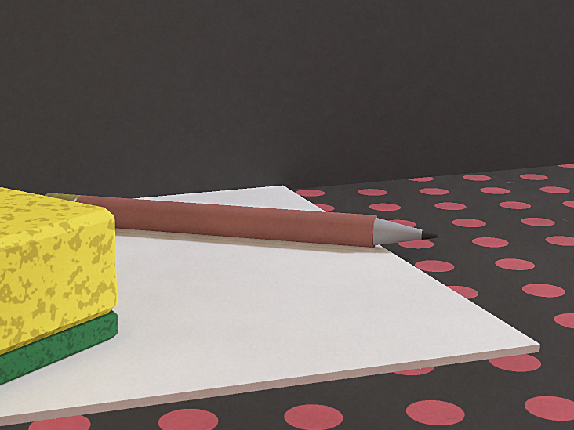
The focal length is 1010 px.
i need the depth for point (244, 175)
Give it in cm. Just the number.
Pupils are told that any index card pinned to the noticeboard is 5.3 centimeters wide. 38.4
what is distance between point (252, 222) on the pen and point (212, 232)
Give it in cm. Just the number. 1.4
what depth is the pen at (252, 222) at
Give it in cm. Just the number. 31.1
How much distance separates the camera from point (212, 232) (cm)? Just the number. 31.5
